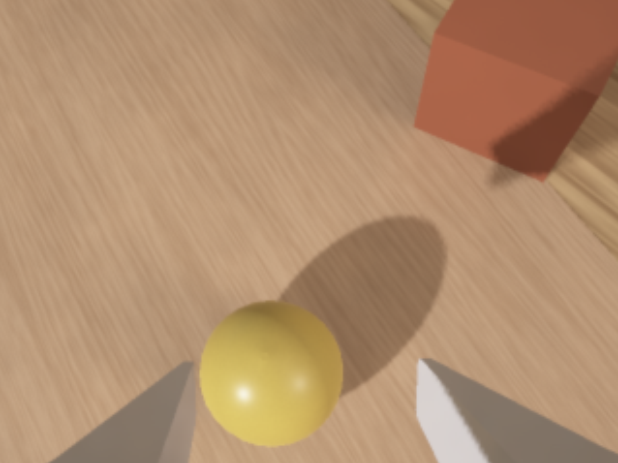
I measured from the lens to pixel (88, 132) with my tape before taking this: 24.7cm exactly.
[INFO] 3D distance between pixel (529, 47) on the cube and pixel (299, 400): 12.4cm
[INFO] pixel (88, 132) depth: 24.7cm
